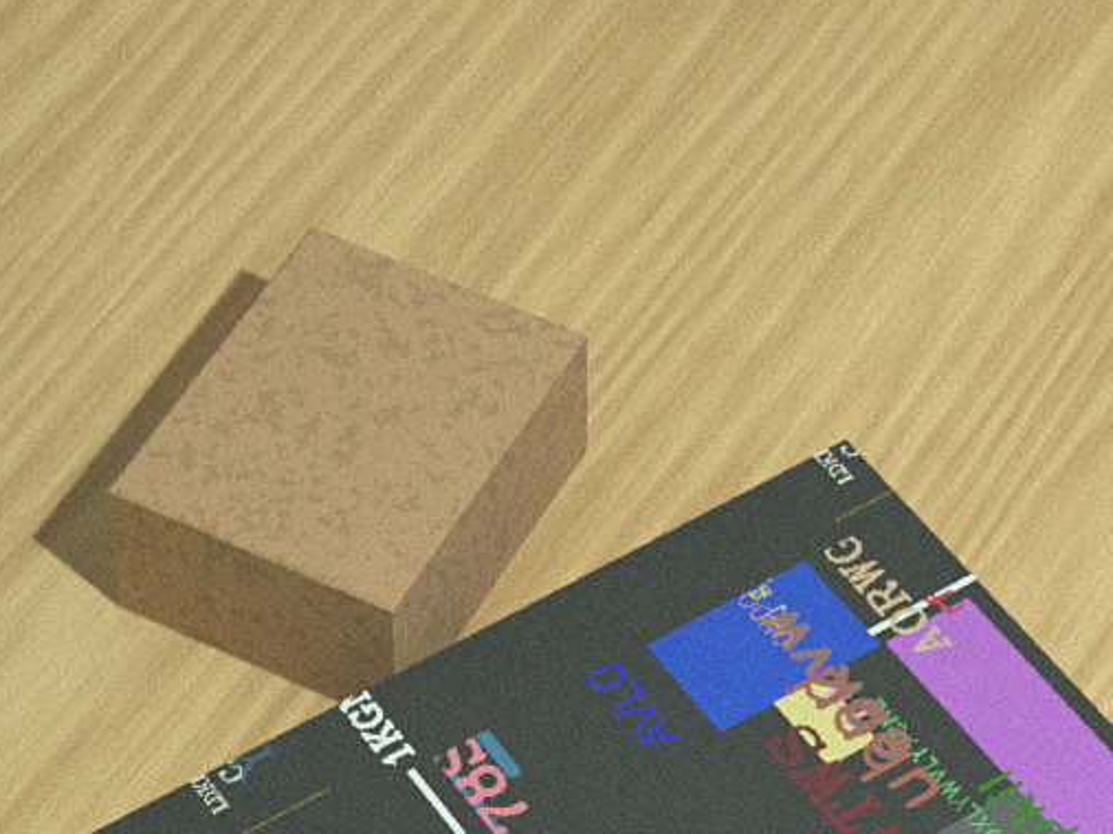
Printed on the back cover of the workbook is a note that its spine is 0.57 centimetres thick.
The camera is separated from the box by 96 centimetres.
